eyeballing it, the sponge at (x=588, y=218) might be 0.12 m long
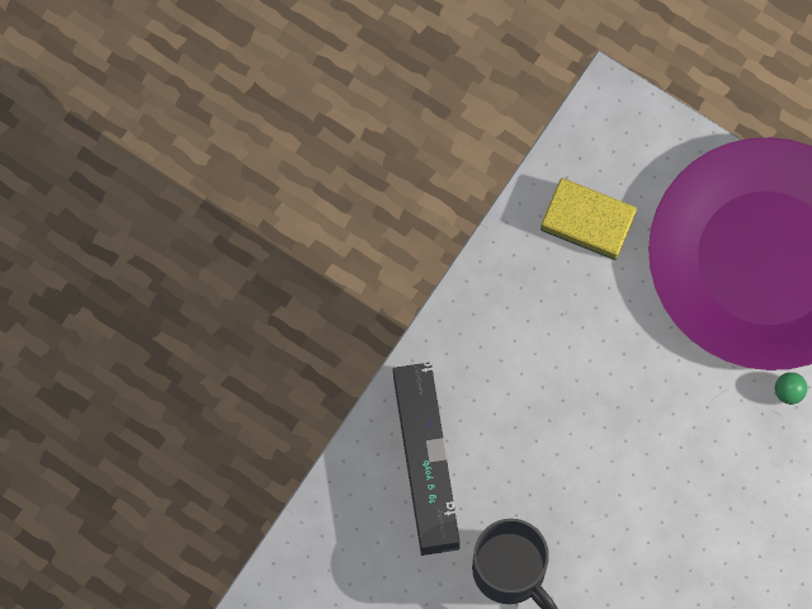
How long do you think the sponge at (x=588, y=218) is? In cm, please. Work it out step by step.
Distance ≈ 330.6 cm
Edges: (549, 203), (626, 233)
Apparent span = sqrt((626 - 549)^2 + (233 - 203)^2) = 83 px
Focal length ≈ 3010 px
Actual span = distance * apparent span / focal length = 330.6 * 83 / 3010 = 9.1 cm
